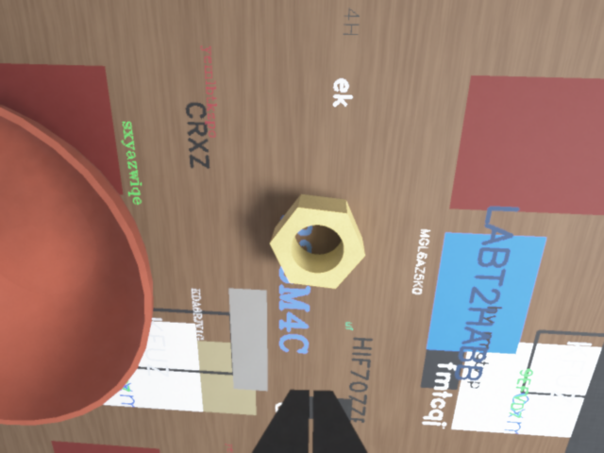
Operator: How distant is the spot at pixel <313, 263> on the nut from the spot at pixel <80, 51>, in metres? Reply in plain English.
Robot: 0.144 m
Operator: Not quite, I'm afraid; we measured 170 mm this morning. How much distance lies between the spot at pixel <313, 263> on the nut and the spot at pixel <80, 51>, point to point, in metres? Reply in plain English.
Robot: 0.17 m, as you mentioned.
